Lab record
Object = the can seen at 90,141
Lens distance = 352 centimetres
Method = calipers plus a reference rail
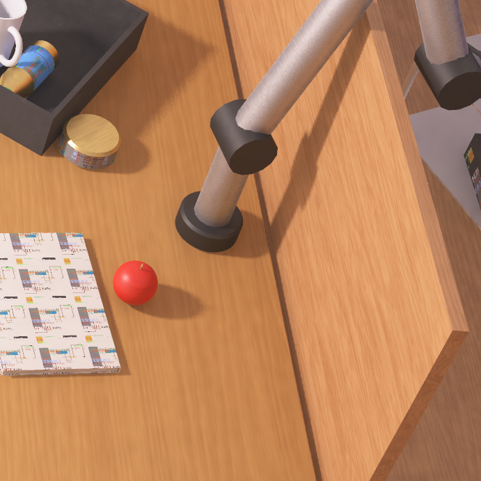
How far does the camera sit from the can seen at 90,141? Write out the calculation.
Depth = 352.0 cm (from the question)
There's nothing to calculate: the depth is 352.0 cm.
